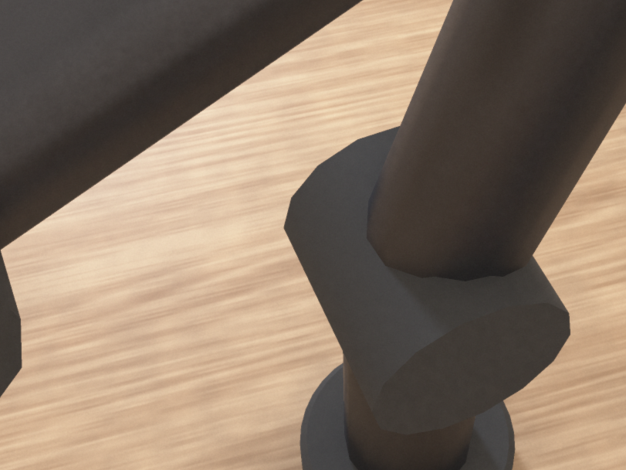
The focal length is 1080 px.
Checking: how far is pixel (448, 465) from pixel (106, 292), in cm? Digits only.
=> 26.7
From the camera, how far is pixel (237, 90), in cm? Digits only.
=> 82.2
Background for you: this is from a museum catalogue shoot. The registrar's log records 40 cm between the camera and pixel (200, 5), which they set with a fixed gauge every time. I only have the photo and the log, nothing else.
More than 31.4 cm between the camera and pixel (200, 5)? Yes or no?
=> yes
